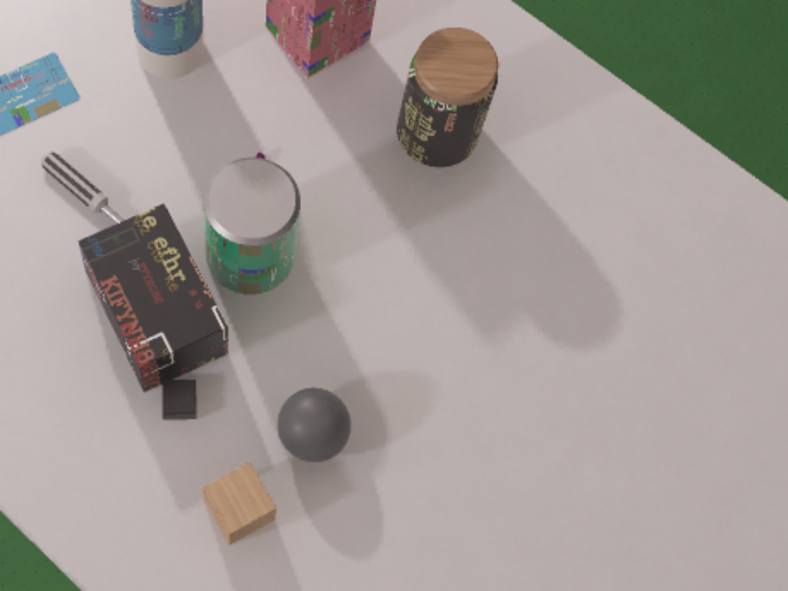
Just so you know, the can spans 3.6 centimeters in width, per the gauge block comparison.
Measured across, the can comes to 3.6 centimeters.
